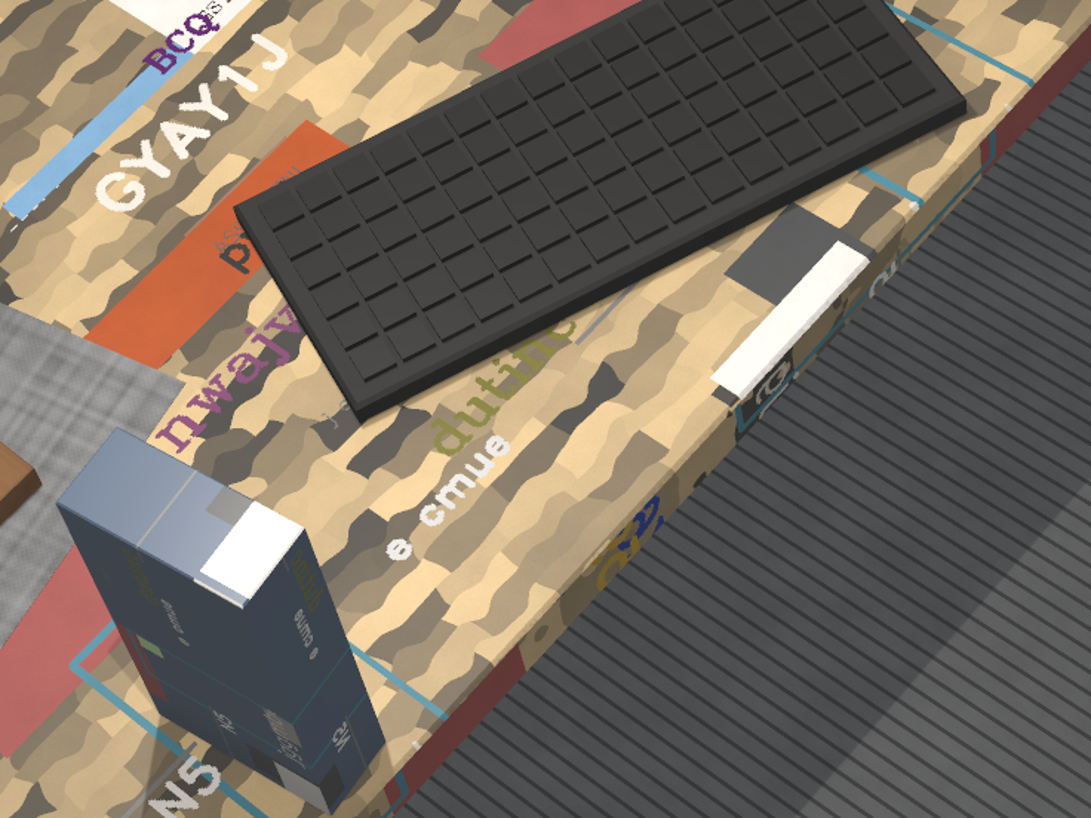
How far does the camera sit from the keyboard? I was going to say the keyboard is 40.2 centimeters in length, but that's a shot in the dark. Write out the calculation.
Actual span ~ 30.1 cm
Opposite edges: (295, 315), (891, 11)
Span in pixels = sqrt((891 - 295)**2 + (315 - 11)**2) = 669 px
Focal length ~ 3240 px
Distance = focal length * actual span / span in pixels = 3240 * 30.1 / 669 = 145.8 cm
